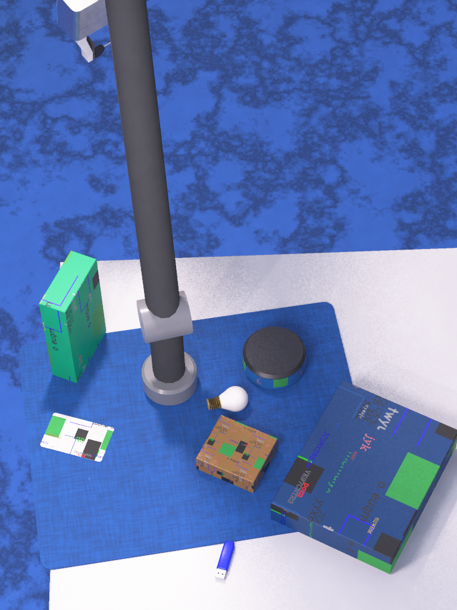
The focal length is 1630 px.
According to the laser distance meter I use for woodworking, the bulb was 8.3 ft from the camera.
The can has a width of 0.3 ft.
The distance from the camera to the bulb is 8.3 ft.
